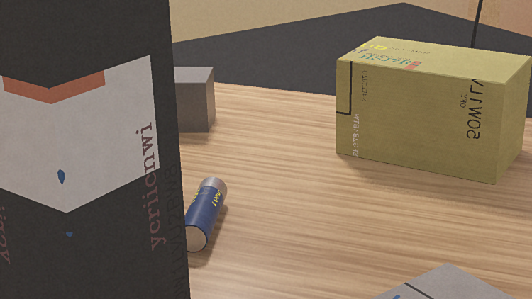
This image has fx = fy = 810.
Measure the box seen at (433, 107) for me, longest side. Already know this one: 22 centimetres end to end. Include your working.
Physical size = 22.0 cm, as given
No estimate is needed, so the answer is 22.0 cm.
